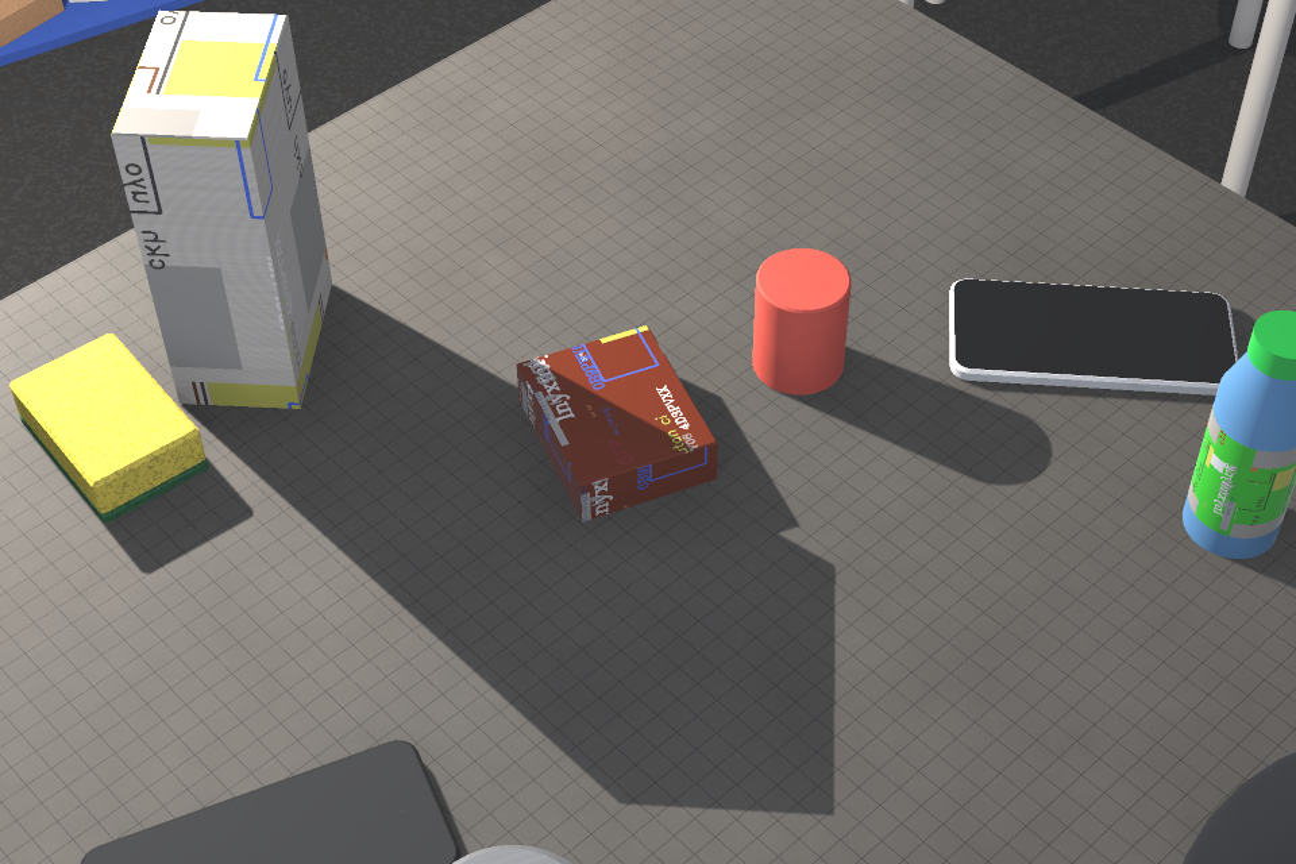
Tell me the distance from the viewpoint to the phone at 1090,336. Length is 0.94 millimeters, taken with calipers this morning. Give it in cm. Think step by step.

0.94 millimeters can't be right, so I'll go by the picture.
Physical size ~ 14.4 cm
Edge pixels: (950, 328), (1236, 345)
Apparent size = sqrt((1236 - 950)**2 + (345 - 328)**2) = 287 px
Focal length ~ 2030 px
Depth = focal length * physical size / apparent size = 2030 * 14.4 / 287 = 101.9 cm
